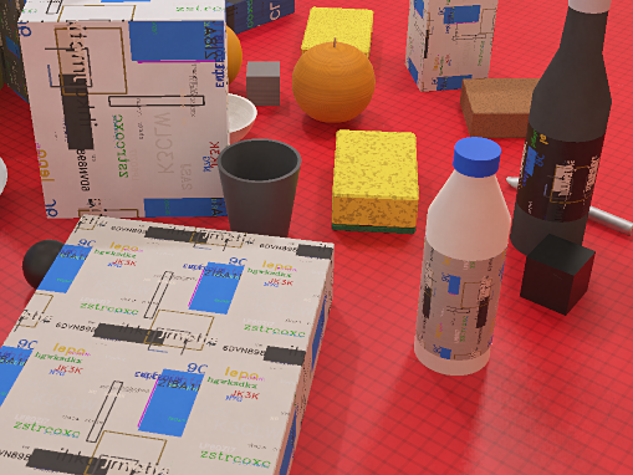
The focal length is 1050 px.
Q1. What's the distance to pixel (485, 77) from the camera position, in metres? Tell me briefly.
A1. Roughly 1.133 m from the viewpoint.

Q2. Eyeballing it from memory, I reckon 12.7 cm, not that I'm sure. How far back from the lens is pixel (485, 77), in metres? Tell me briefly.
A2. About 1.133 m.

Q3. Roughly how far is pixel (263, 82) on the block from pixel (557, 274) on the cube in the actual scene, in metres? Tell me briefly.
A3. Around 0.404 m, point to point.

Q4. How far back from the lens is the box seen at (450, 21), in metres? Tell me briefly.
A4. It's about 1.087 m away.

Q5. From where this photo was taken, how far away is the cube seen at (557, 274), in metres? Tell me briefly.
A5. Roughly 0.817 m.

